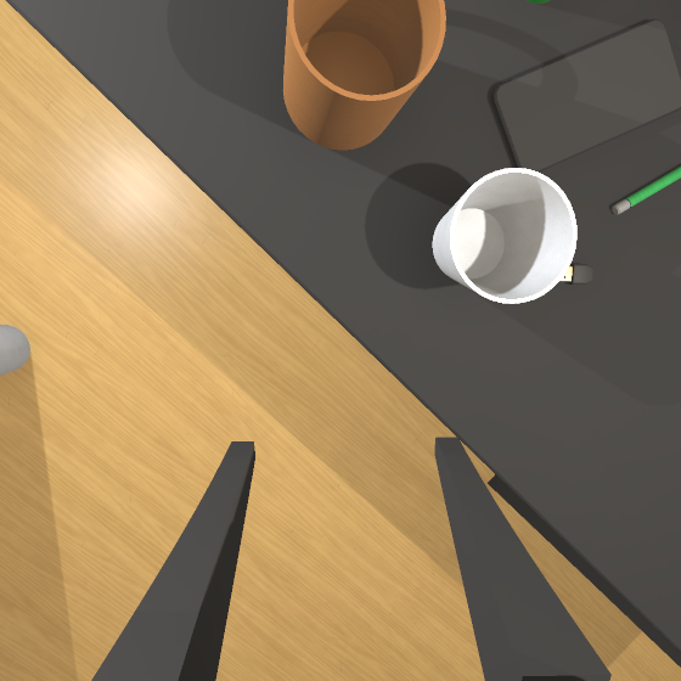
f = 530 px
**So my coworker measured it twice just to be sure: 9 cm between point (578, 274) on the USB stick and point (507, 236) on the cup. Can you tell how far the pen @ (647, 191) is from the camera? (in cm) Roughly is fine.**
56 cm

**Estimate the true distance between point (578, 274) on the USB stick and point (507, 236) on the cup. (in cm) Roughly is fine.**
9 cm

